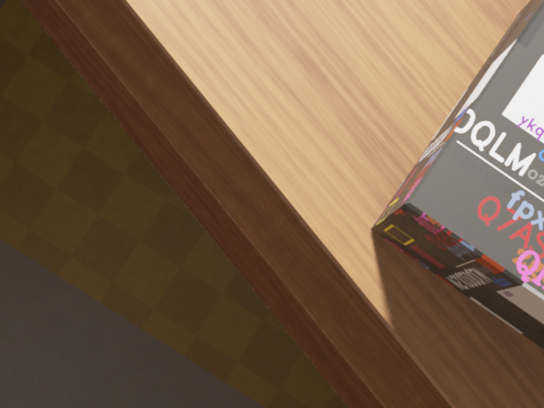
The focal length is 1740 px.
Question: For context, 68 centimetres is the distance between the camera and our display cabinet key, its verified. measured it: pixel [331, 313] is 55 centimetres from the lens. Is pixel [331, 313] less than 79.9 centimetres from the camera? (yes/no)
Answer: Yes.

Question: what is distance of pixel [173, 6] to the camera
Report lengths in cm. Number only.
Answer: 38.6

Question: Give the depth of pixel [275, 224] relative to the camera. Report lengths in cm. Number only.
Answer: 55.2

